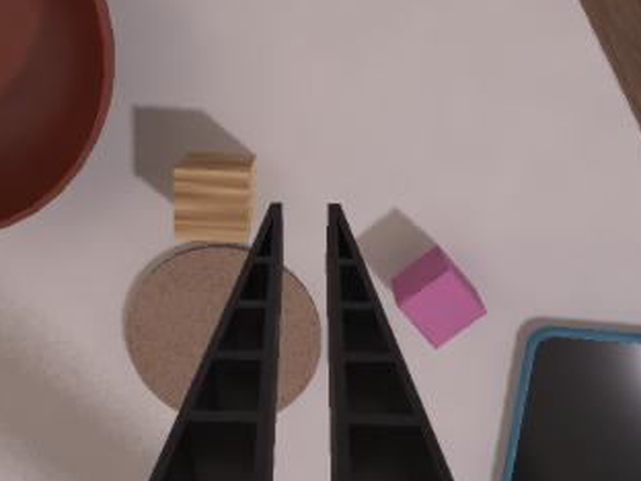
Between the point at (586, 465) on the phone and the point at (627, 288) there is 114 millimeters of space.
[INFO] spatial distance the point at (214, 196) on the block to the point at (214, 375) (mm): 203
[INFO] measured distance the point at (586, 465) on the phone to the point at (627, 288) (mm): 114
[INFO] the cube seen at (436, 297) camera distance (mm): 356
